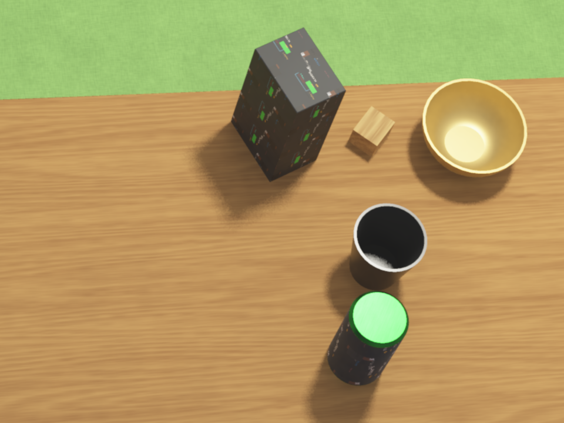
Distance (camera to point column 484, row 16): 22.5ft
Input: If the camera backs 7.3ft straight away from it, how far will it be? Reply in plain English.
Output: That would be 29.8ft.
